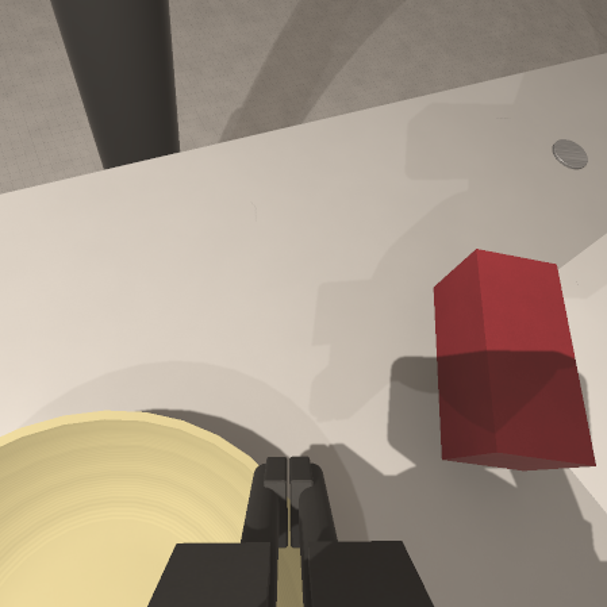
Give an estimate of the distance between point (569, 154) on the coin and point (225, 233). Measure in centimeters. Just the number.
24.3
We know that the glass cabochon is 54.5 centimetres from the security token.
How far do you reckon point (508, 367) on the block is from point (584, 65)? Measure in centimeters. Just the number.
31.1
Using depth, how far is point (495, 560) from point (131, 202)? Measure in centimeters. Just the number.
23.3
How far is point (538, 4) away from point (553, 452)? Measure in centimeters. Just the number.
215.3
